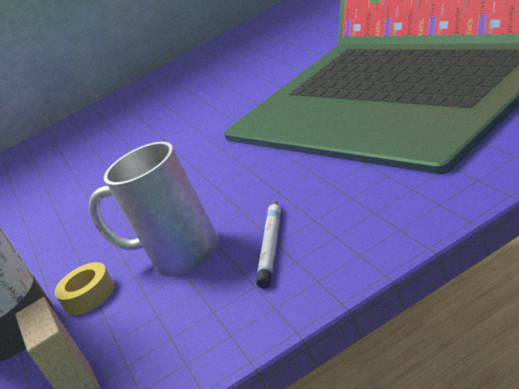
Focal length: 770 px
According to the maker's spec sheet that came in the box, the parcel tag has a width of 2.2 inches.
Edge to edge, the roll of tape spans 2 inches.
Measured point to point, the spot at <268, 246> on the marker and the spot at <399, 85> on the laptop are 10.7 inches apart.
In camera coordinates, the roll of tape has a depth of 27.5 inches.
